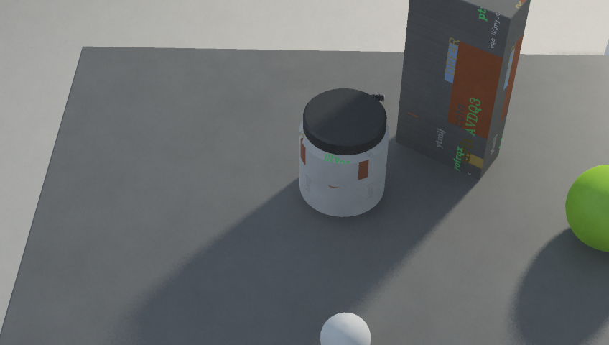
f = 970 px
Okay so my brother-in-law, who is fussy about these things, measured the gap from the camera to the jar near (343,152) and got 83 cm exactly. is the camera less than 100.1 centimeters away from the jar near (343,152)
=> Yes.
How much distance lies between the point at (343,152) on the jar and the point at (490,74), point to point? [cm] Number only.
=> 14.3
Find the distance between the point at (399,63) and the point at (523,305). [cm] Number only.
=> 32.8
